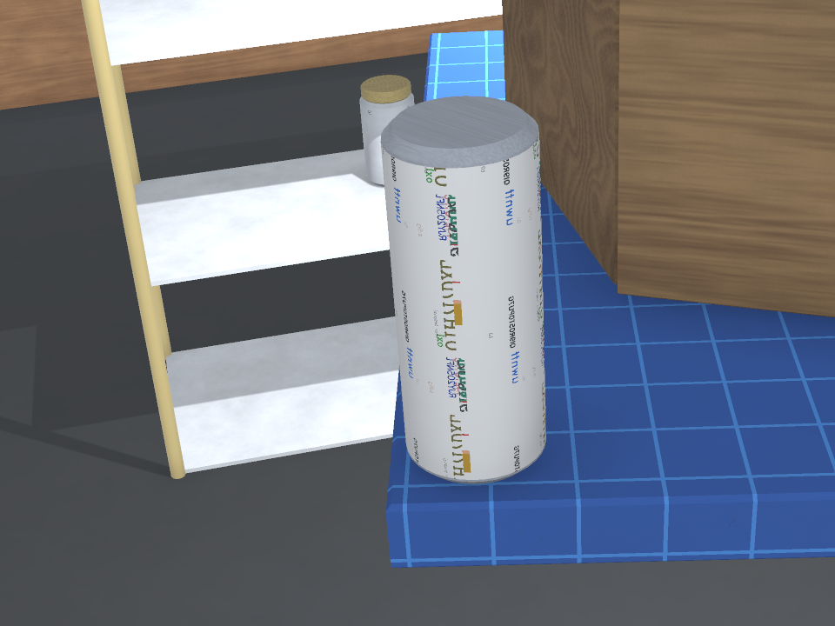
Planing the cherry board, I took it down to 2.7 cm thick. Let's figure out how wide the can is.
The physical width of the can comes out to 5.2 cm.
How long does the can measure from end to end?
Along its longest axis, the can measures 13.9 cm.
